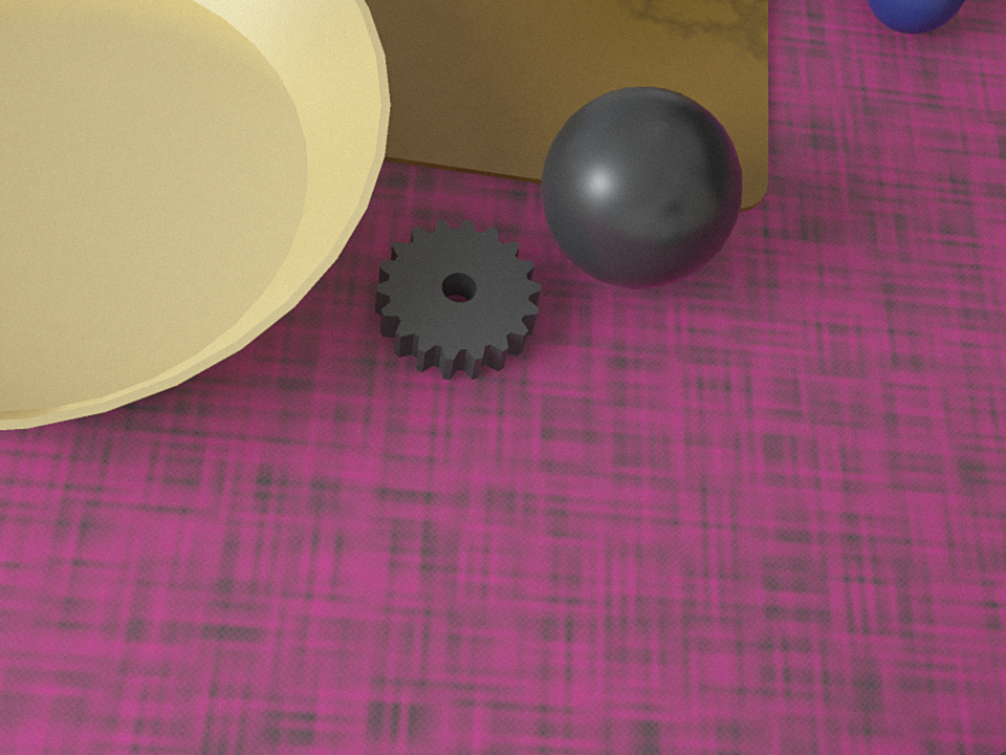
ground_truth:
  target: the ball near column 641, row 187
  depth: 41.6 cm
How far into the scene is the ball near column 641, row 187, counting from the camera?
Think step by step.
Depth = 41.6 cm (given)
Answer: 41.6 cm
